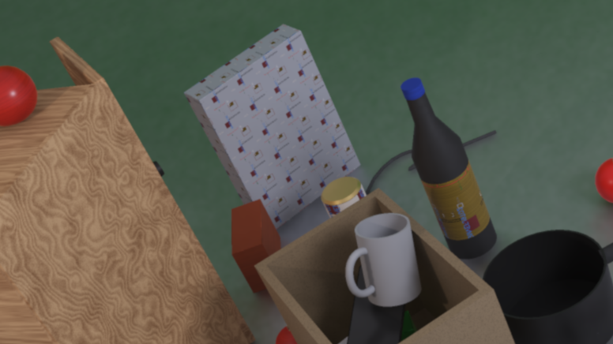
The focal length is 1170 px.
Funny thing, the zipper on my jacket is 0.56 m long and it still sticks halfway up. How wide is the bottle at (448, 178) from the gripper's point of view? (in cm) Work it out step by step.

Depth ~ 169.3 cm
Edge pixels: (419, 177), (467, 158)
Size in pixels = sqrt((467 - 419)**2 + (177 - 158)**2) = 52 px
Actual size = depth * size in pixels / focal length = 169.3 * 52 / 1170 = 7.5 cm
